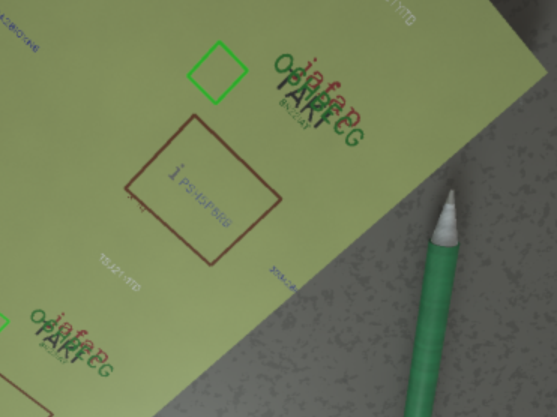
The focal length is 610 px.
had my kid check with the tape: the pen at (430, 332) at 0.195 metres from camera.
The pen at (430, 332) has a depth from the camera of 0.195 metres.
